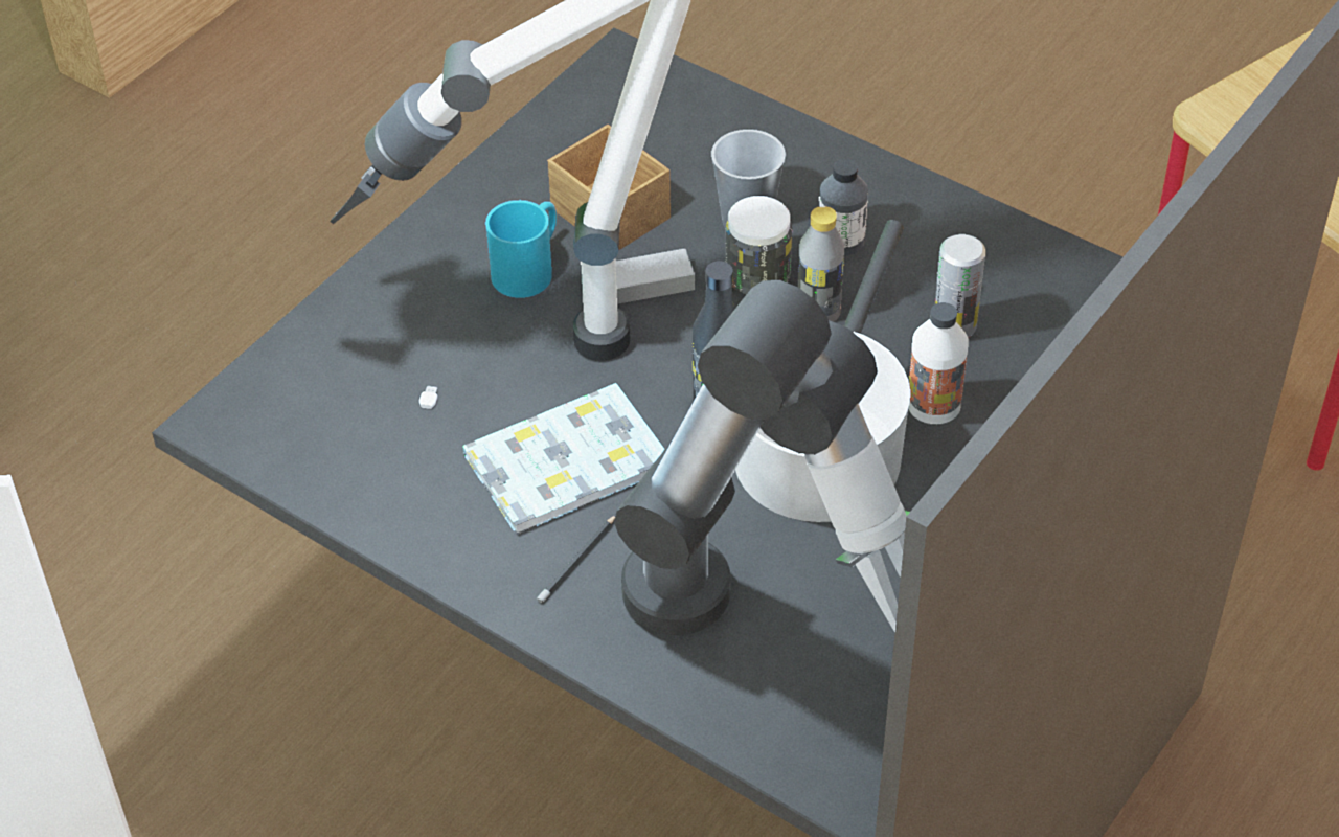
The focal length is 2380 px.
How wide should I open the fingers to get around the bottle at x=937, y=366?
It measures about 0.06 m.
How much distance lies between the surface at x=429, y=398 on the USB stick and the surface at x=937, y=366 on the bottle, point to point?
Approximately 0.6 m.
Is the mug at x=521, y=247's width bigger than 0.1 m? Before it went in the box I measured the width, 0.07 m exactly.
No.
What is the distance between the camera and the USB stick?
That's 2.67 m.
